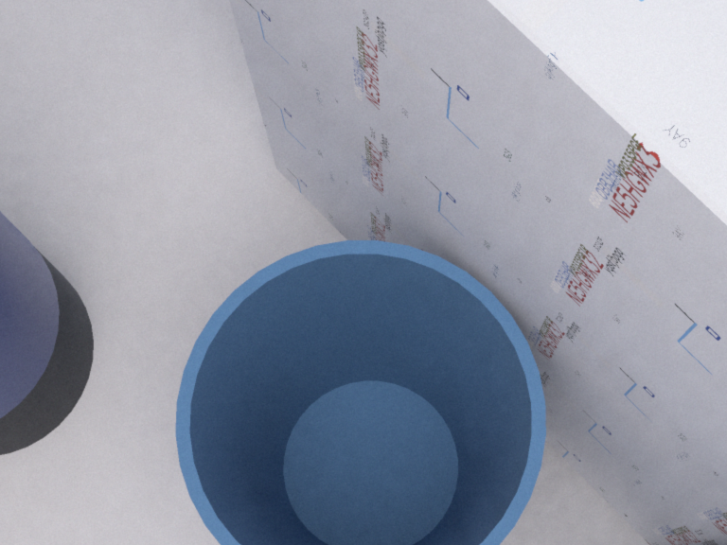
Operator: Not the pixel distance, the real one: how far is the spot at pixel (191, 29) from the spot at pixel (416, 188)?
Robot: Roughly 153 mm in a straight line.
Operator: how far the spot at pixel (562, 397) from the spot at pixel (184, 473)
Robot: ~93 mm
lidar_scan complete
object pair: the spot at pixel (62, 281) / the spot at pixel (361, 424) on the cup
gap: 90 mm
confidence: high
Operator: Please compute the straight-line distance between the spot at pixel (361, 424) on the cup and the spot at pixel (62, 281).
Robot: It comes to 90 mm.
